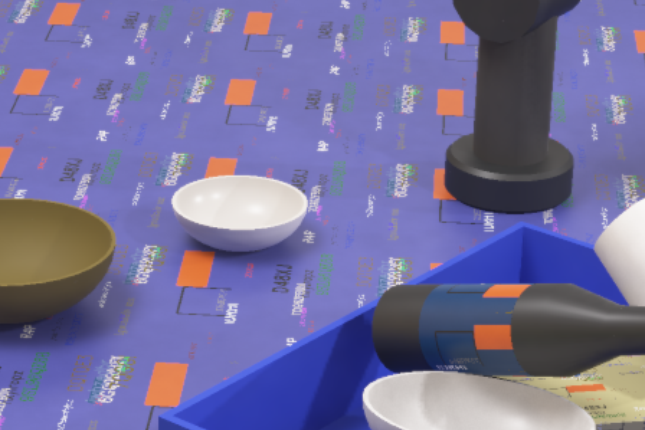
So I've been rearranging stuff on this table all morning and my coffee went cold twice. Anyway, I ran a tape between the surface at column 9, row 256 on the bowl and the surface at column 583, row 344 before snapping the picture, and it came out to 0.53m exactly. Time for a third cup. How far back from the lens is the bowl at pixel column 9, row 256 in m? roughly 1.85m
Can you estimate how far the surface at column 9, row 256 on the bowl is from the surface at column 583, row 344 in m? 0.53m
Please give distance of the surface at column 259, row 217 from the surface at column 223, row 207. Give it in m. roughly 0.03m
